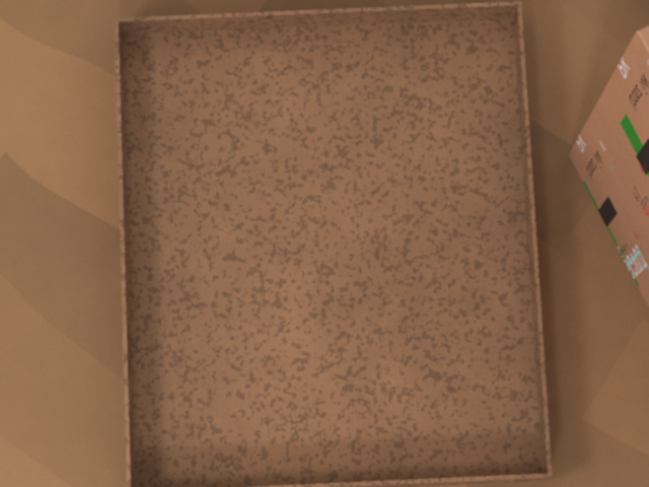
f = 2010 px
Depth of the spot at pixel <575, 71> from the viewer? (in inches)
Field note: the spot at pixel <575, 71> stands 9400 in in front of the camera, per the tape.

9400 in can't be right. It looks like about 42.3 in.

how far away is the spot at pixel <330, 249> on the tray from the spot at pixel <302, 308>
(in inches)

1.4 in

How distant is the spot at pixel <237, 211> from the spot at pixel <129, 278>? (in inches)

2.6 in

